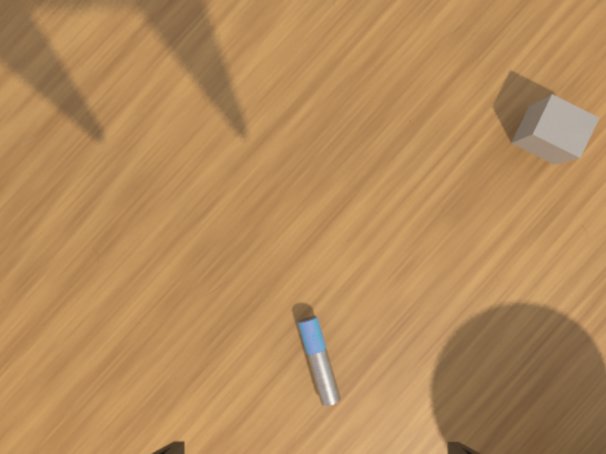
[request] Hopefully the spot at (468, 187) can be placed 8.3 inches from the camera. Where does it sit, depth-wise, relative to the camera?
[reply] 10.2 inches
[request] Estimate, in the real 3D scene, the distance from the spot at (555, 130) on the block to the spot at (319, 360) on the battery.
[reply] 6.3 inches
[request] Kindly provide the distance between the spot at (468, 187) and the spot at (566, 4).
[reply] 4.4 inches
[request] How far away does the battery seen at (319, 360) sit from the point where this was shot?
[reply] 9.7 inches
